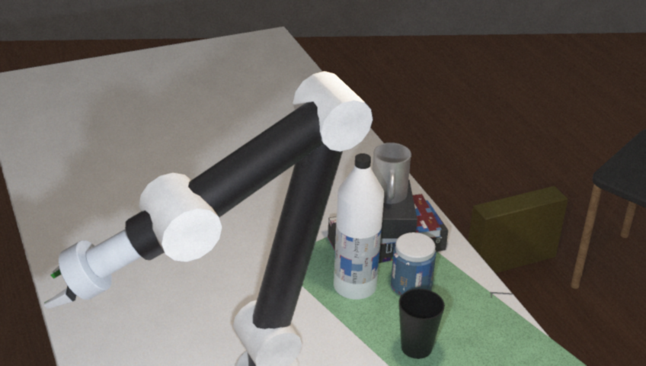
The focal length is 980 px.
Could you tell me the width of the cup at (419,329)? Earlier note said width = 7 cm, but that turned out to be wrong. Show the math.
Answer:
Distance from the camera ≈ 178.4 cm
Endpoints: (400, 323), (439, 323)
Apparent size = 439 − 400 = 39 px
Actual size = distance from the camera × apparent size / focal length = 178.4 × 39 / 980 = 7.1 cm
